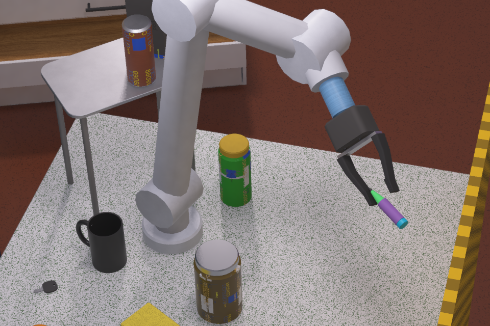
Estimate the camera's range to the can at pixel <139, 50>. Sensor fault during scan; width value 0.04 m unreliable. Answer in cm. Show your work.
Actual size ≈ 5.2 cm
Opposite edges: (125, 52), (153, 49)
Size in the image = √((153 − 125)² + (52 − 49)²) = 28 px
Focal length ≈ 1350 px
Distance = focal length × actual size / size in the image = 1350 × 5.2 / 28 = 250.7 cm
